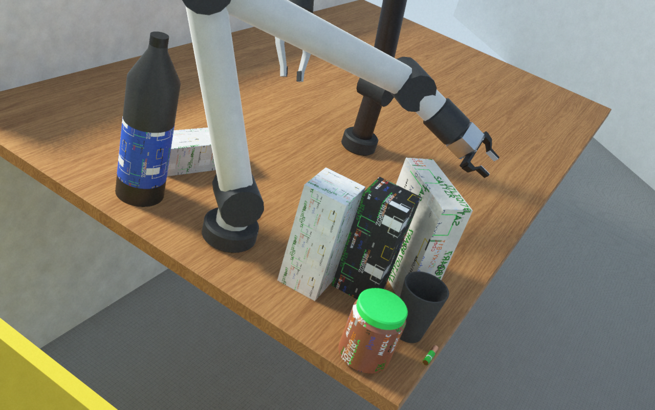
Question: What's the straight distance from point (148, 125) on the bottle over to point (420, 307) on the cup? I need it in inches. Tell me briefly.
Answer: Around 21.2 inches, point to point.

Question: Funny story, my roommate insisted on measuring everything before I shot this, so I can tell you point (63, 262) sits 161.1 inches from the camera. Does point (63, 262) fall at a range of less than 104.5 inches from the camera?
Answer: No.

